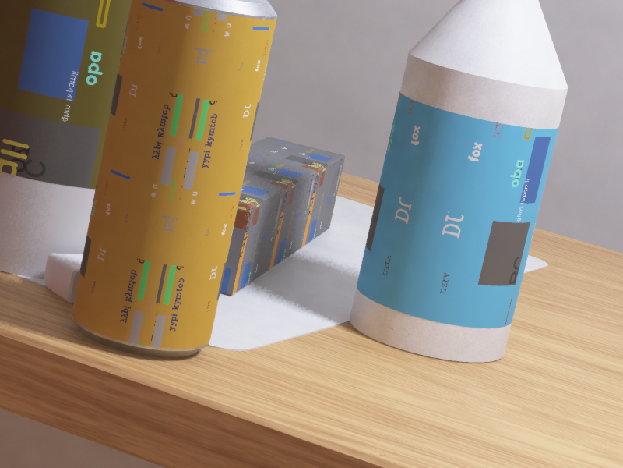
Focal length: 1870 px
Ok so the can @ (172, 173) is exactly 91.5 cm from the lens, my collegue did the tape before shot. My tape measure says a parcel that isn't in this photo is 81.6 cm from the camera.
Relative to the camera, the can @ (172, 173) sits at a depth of 91.5 cm.
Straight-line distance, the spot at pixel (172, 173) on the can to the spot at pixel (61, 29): 14.3 cm.
